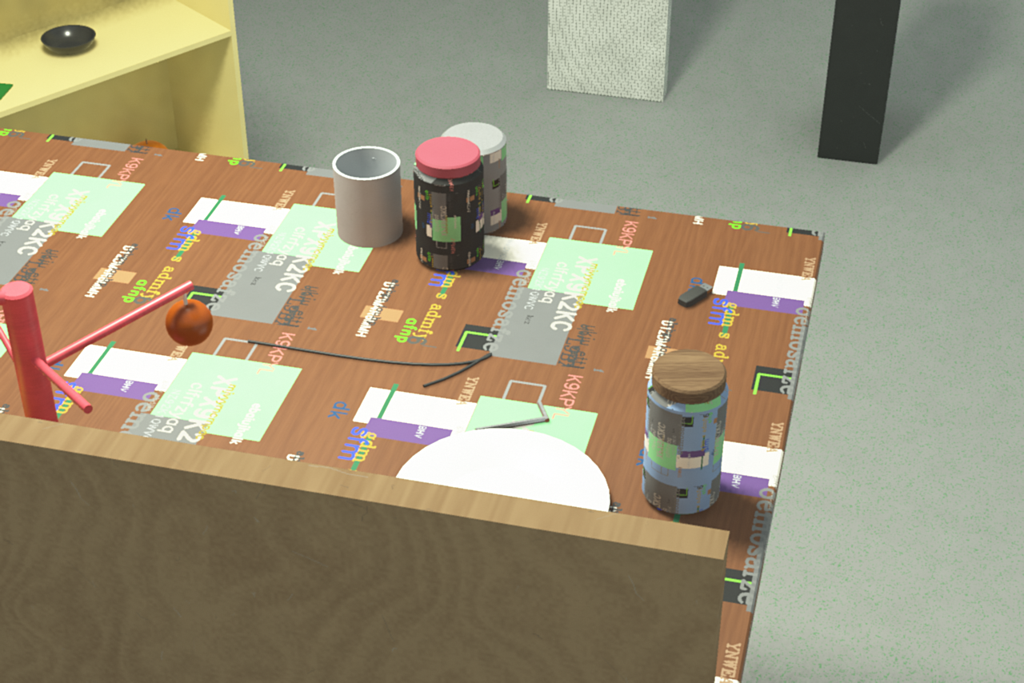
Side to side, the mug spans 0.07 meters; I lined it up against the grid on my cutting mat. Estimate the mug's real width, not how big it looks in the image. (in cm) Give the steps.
Actual size = 7.0 cm (your figure)
No estimate is needed, so the answer is 7.0 cm.
